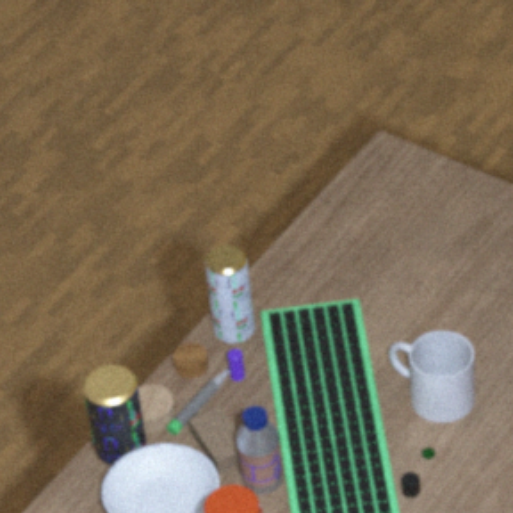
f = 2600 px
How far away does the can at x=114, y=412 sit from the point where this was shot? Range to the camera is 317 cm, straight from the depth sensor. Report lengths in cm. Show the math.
Distance = 317.0 cm (as stated)
So the depth is 317.0 cm.
